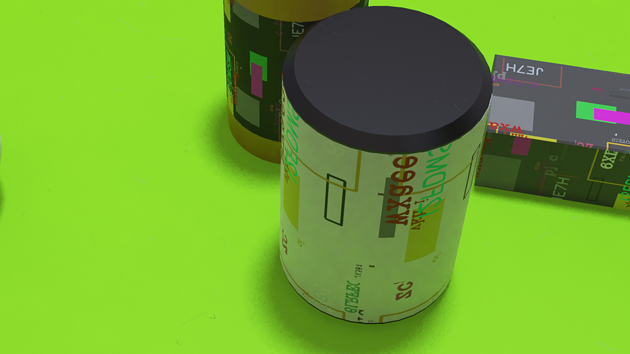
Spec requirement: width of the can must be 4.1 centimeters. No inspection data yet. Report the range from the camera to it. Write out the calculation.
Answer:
Physical span: about 7.1 cm
Opposite edges: (281, 143), (471, 185)
Span in pixels = sqrt((471 - 281)^2 + (185 - 143)^2) = 195 px
Focal length: about 1080 px
Distance = focal length * physical span / span in pixels = 1080 * 7.1 / 195 = 39.3 cm
